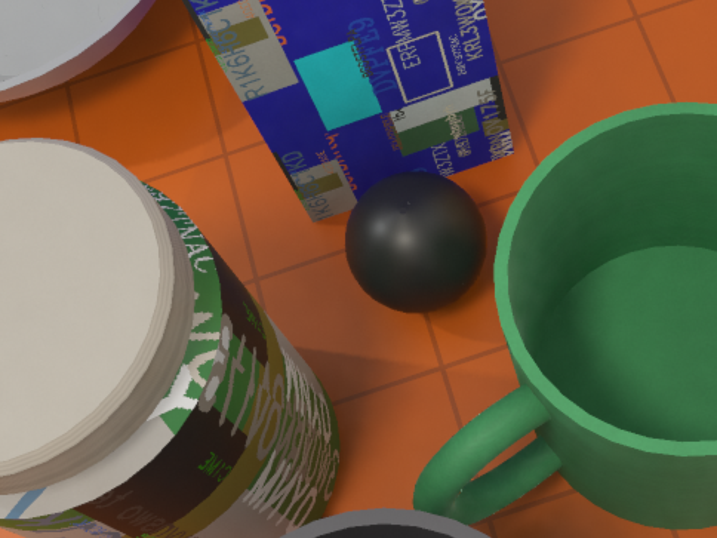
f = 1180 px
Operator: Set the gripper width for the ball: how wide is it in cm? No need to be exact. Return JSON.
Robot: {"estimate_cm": 4}
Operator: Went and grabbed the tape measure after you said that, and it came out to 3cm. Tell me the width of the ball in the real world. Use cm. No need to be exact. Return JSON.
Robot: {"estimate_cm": 3}
